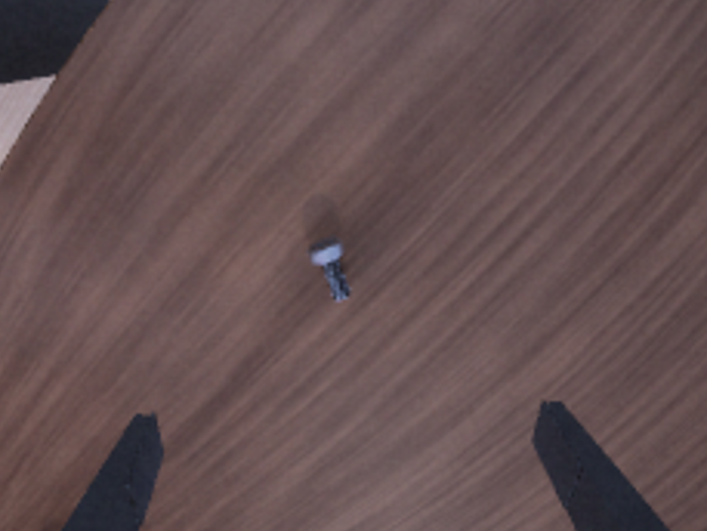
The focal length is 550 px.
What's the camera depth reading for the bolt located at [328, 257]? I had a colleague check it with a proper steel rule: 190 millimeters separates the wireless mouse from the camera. Around 222 millimeters
